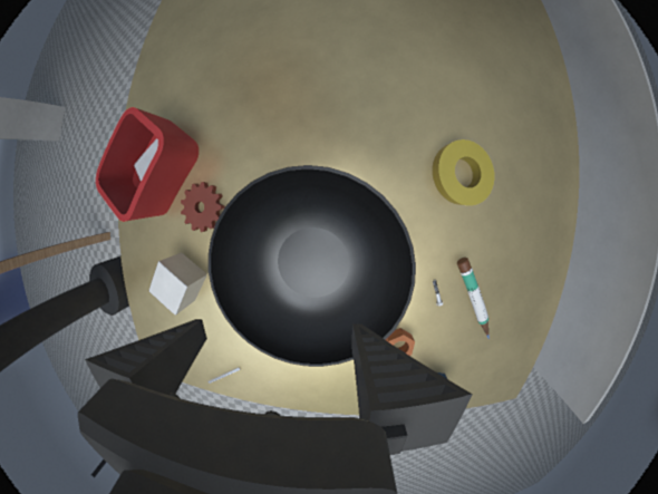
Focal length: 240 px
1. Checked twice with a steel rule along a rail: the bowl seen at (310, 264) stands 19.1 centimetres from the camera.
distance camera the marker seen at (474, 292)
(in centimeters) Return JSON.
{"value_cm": 18}
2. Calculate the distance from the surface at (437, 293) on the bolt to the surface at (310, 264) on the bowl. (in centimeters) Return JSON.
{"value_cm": 11}
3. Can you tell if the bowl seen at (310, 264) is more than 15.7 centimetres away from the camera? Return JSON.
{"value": true}
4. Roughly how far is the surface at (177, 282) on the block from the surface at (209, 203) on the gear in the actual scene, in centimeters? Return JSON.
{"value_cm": 7}
